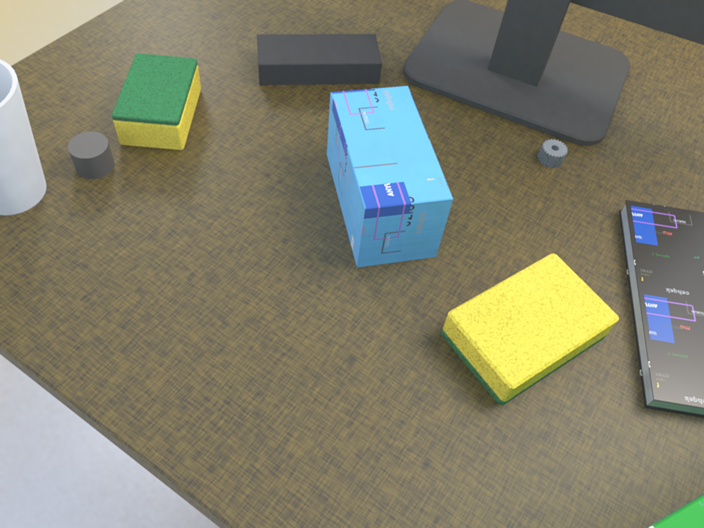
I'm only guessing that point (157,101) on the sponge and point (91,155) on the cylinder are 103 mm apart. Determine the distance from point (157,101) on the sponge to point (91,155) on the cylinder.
~77 mm.
